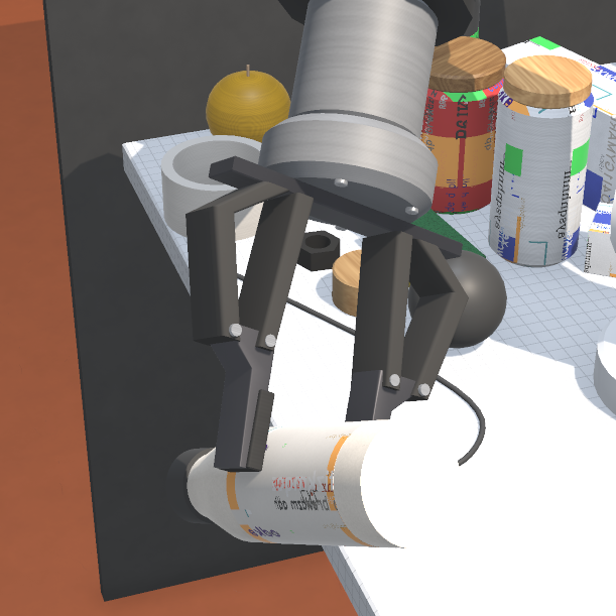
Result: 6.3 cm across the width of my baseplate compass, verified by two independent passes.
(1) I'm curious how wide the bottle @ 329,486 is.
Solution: 4.2 cm
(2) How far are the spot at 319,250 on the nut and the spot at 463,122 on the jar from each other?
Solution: 15.6 cm
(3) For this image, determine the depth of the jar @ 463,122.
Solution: 128.1 cm
